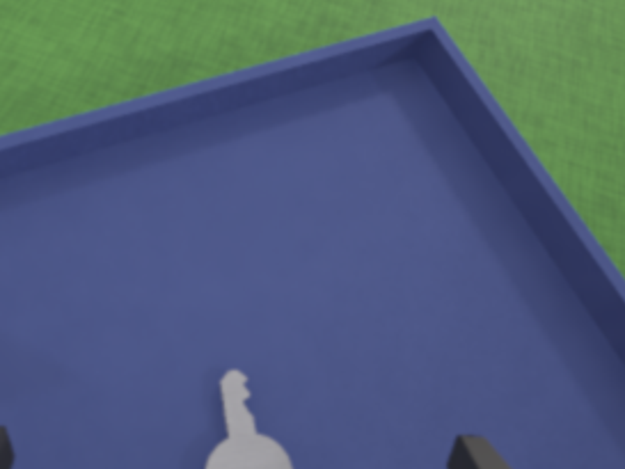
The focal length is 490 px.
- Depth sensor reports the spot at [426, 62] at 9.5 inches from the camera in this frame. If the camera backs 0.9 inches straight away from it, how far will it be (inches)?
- 10.4 inches
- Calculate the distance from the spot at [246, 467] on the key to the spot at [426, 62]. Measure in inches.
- around 7.4 inches
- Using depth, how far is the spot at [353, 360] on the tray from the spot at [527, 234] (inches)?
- around 3.6 inches
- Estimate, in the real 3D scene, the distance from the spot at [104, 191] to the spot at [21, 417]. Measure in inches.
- around 3.4 inches
